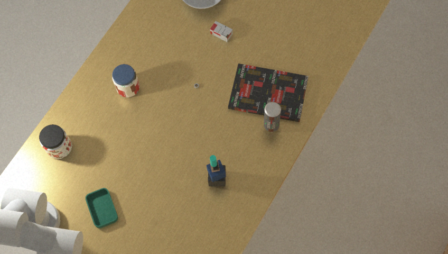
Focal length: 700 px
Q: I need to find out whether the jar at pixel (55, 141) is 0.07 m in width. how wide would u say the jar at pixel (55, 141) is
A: 0.08 m
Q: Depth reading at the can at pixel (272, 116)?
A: 2.23 m
